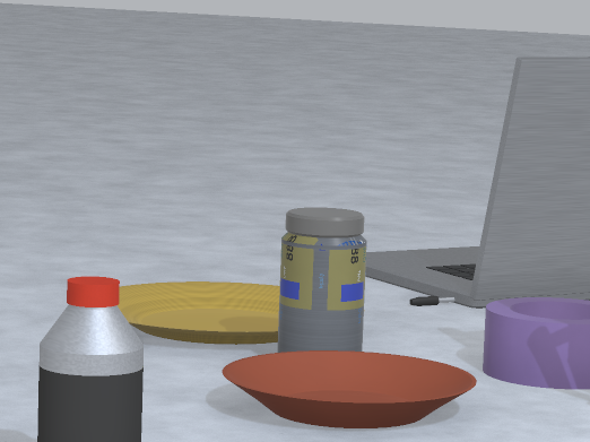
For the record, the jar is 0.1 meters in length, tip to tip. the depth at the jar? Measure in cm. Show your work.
Real size ~ 10.0 cm (as stated)
Endpoints: (320, 350), (325, 209)
Size in the image = sqrt((325 - 320)**2 + (350 - 209)**2) = 141 px
Focal length ~ 2380 px
Depth = focal length * real size / size in the image = 2380 * 10.0 / 141 = 168.8 cm
